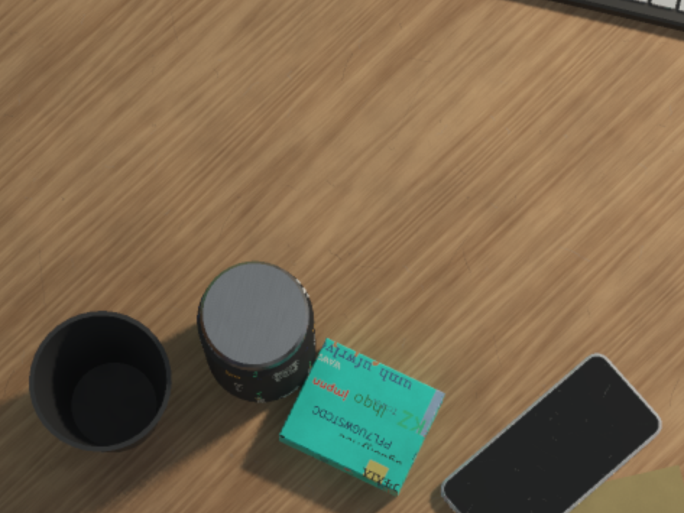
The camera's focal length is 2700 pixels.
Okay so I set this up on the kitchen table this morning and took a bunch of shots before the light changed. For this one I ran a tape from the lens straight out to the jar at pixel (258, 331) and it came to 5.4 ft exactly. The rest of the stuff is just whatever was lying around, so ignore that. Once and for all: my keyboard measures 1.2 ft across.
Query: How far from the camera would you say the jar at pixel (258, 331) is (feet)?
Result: 5.4 ft
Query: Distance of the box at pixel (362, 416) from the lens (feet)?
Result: 5.7 ft
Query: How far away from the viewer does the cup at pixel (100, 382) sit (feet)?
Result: 5.8 ft
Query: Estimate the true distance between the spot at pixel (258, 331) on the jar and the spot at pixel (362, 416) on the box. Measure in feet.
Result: 0.4 ft
